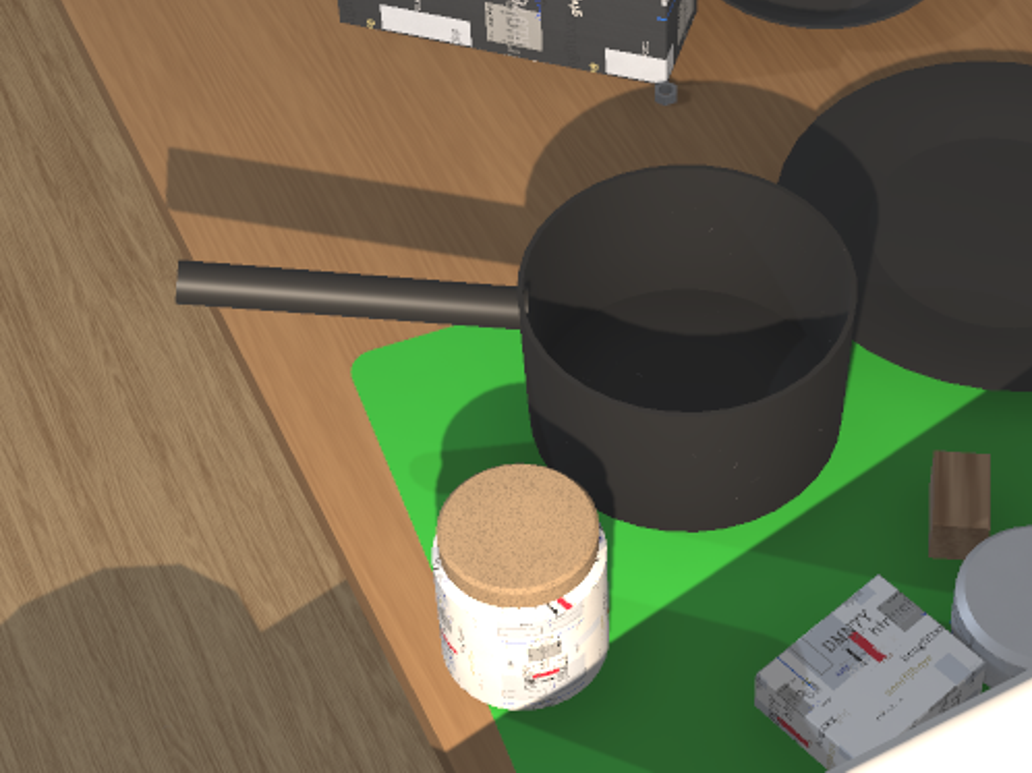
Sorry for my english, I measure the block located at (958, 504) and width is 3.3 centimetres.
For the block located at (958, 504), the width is 3.3 centimetres.
